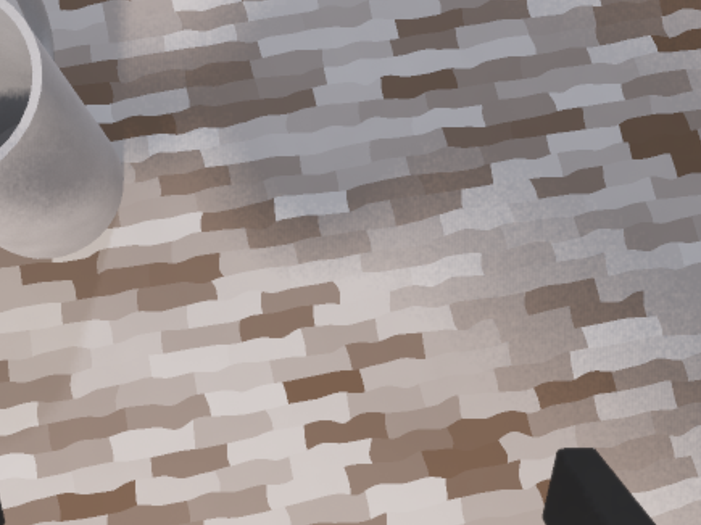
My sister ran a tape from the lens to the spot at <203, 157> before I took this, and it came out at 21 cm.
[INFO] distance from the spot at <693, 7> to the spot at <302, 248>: 17 cm
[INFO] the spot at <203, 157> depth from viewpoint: 21 cm
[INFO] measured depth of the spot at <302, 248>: 21 cm
